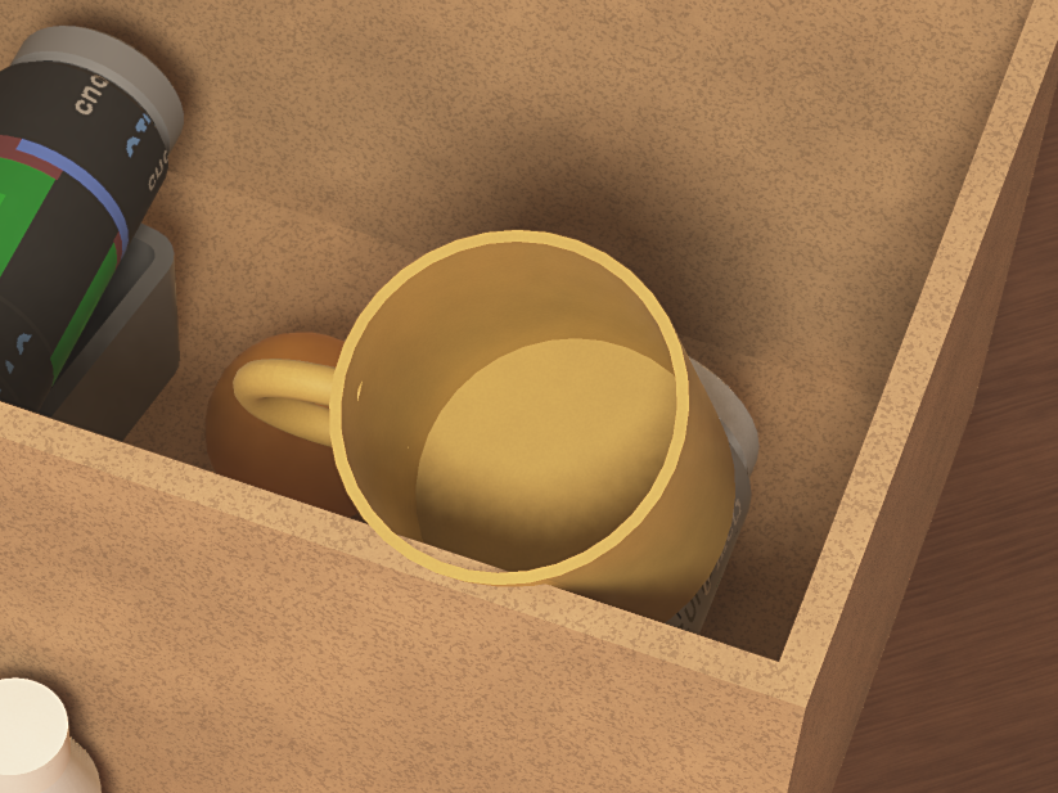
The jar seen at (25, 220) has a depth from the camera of 42.1 inches.
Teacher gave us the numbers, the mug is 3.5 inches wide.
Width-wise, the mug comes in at 3.5 inches.
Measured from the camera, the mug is 39.1 inches away.
